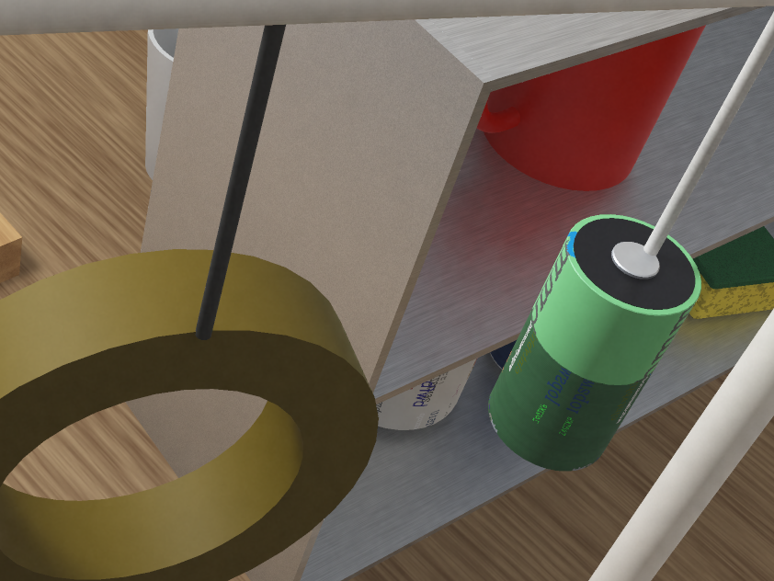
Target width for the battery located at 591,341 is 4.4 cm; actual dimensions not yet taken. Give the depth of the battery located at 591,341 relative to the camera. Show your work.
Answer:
Real size ≈ 3.2 cm
Opposite edges: (532, 308), (648, 378)
Apparent size = sqrt((648 - 532)^2 + (378 - 308)^2) = 135 px
Focal length ≈ 1280 px
Distance from the camera = focal length * real size / apparent size = 1280 * 3.2 / 135 = 30.3 cm
